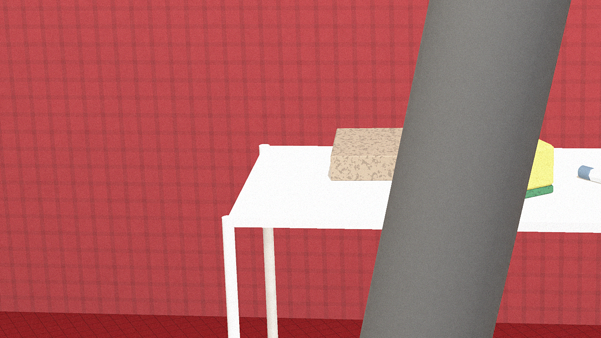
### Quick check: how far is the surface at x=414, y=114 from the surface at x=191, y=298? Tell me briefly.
Around 116.7in.

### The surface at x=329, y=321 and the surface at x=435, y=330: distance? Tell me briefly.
114.1in

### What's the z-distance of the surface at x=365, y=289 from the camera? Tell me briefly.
Estimated at 136in.

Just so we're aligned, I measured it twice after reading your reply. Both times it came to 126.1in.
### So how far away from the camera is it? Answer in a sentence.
I'll go with the given 126.1in.

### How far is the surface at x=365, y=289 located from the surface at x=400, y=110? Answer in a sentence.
It comes to 13.9in.

